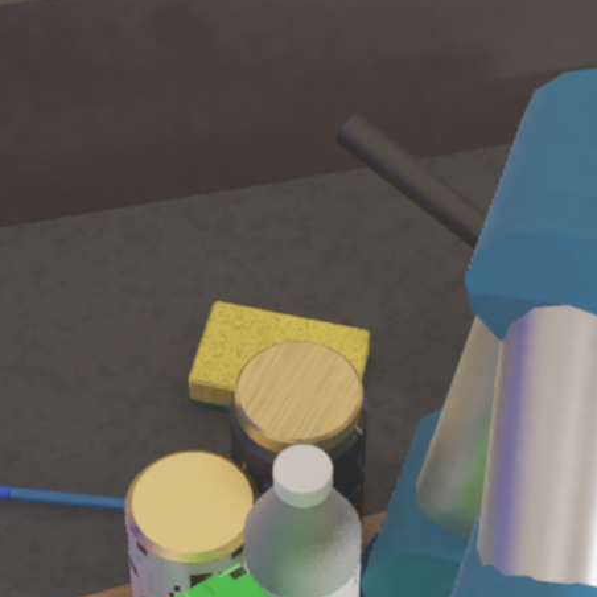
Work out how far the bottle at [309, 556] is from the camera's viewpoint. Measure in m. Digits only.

1.3

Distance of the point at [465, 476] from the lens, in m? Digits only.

1.28

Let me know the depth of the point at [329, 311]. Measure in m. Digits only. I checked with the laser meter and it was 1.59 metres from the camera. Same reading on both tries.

1.59

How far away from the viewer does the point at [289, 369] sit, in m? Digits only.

1.38

